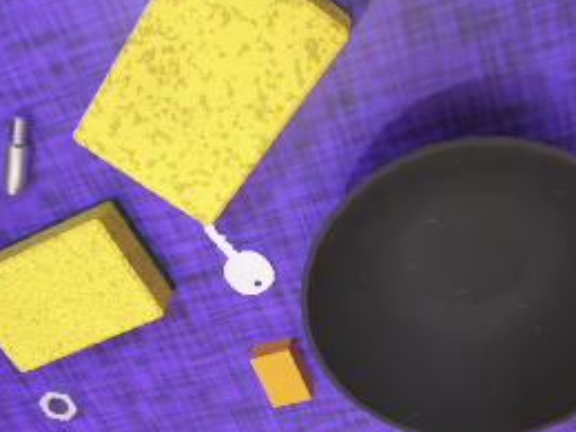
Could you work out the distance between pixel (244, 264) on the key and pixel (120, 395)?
4.7 inches
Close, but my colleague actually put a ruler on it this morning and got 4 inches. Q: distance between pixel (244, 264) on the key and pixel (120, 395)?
4 inches
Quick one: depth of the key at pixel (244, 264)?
13.2 inches
